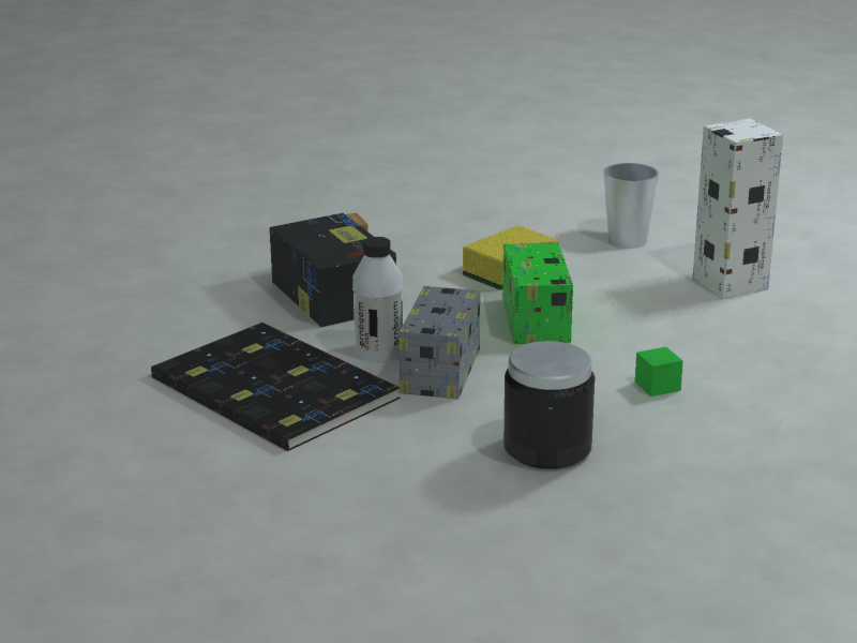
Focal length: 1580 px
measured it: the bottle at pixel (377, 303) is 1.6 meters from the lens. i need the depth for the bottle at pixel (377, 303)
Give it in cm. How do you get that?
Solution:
Distance from the camera ≈ 160.0 cm (your figure)
So the depth is 160.0 cm.
